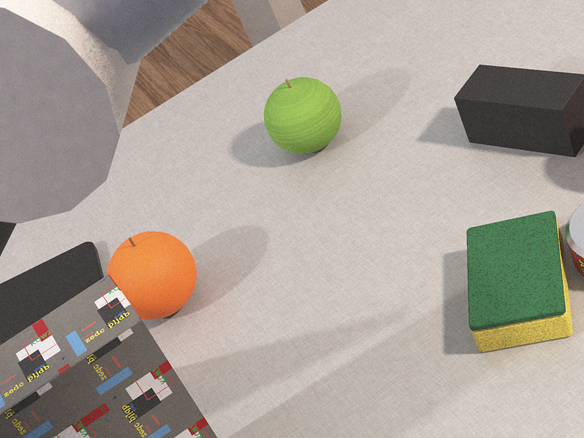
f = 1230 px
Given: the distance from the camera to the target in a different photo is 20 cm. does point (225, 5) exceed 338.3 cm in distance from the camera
Nope
